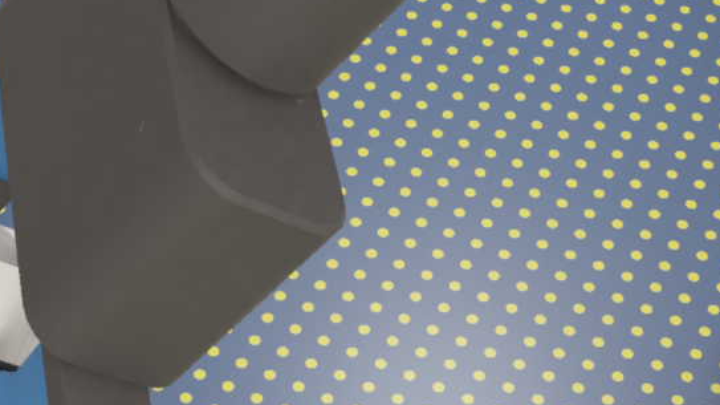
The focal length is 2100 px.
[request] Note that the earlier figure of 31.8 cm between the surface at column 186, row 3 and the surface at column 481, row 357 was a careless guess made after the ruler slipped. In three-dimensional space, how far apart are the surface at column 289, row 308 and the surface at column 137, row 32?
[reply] 40.2 cm
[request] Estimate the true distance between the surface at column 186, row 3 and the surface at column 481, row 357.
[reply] 41.5 cm
